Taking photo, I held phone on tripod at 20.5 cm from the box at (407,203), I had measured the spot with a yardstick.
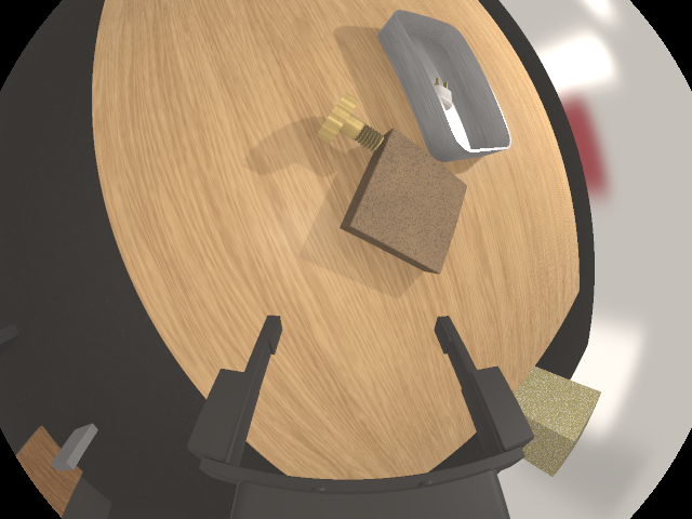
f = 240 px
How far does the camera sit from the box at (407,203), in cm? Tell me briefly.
20.5 cm, as you mentioned.
